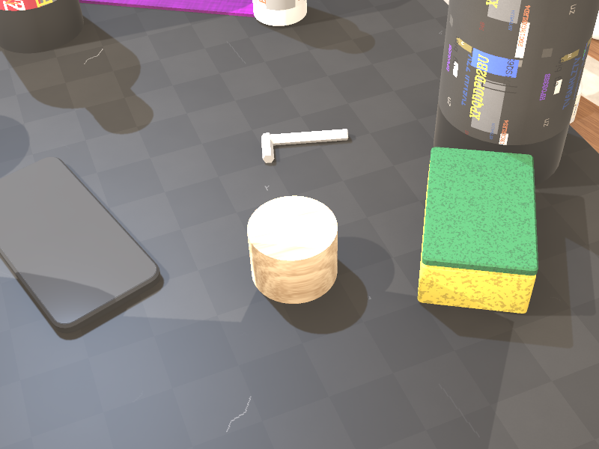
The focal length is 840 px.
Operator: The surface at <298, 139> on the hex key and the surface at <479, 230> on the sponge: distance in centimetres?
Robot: 16.9 centimetres.
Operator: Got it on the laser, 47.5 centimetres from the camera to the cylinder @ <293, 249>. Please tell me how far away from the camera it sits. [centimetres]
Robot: 47.5 centimetres.
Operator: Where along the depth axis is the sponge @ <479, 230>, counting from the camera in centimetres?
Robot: 47.8 centimetres.
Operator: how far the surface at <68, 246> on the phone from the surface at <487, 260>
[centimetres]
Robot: 25.6 centimetres.
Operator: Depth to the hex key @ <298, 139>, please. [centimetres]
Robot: 59.5 centimetres.
